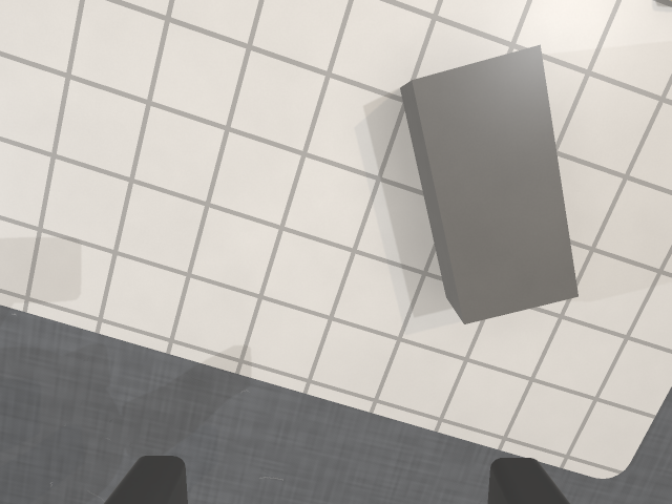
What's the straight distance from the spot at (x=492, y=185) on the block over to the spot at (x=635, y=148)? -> Measured point to point, the spot at (x=492, y=185) on the block and the spot at (x=635, y=148) are 3.6 in apart.
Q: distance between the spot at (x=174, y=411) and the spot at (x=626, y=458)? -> Going straight from the spot at (x=174, y=411) to the spot at (x=626, y=458) covers 10.4 in.
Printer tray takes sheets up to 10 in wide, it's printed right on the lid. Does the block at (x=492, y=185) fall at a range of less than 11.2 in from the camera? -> yep
